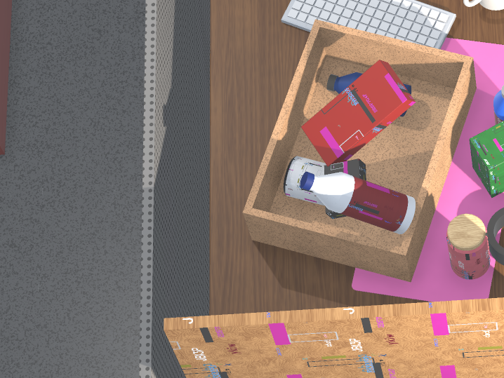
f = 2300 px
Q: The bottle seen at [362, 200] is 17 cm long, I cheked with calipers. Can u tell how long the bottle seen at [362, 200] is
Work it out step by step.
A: Actual span = 17.0 cm (your figure)
No estimate is needed, so the answer is 17.0 cm.
